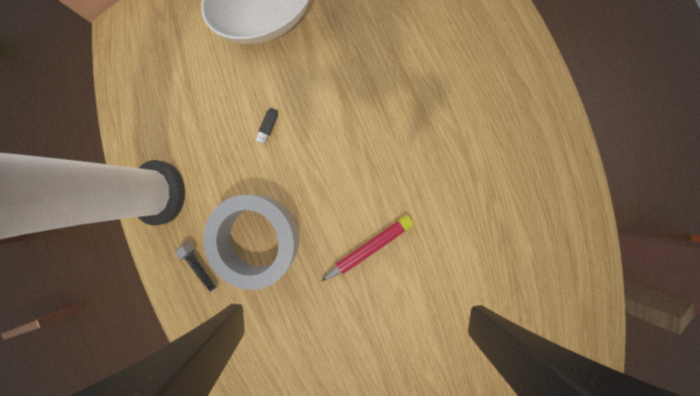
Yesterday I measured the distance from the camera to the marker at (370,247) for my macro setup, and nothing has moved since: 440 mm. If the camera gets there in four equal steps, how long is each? 110 mm
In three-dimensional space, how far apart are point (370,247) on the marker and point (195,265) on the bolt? around 274 mm
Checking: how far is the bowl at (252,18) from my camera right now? around 449 mm
